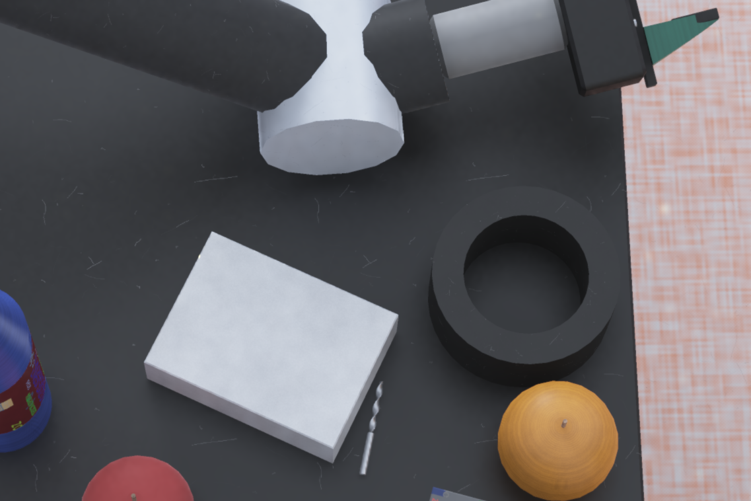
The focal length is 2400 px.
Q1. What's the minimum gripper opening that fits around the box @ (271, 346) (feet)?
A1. 0.4 ft

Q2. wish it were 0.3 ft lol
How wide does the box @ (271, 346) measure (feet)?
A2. 0.4 ft

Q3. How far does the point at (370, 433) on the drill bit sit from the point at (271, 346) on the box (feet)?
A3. 0.3 ft

